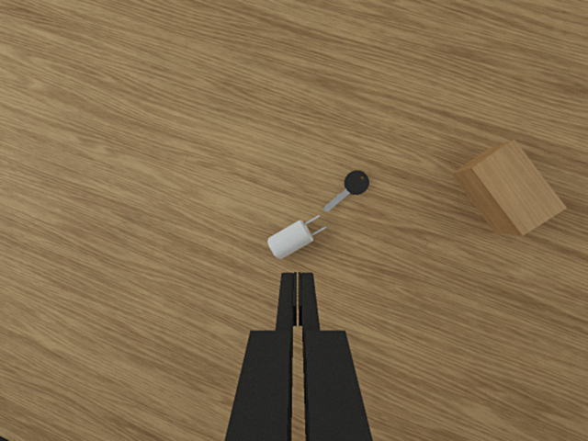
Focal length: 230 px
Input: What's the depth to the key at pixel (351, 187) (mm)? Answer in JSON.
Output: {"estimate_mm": 234}
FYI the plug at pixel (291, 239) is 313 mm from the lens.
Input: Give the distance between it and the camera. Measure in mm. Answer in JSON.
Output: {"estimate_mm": 313}
